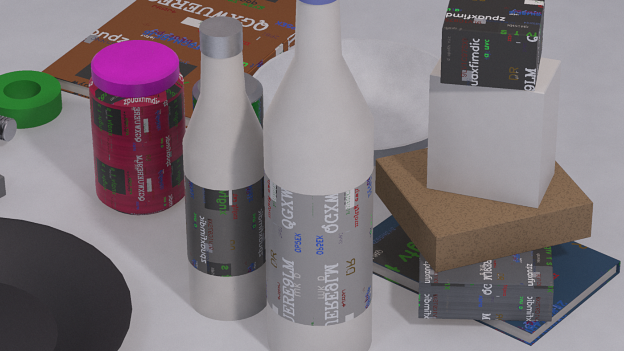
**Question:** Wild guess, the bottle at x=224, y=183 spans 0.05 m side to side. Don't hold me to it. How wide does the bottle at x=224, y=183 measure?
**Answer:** 0.06 m

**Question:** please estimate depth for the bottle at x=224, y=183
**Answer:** 1.59 m

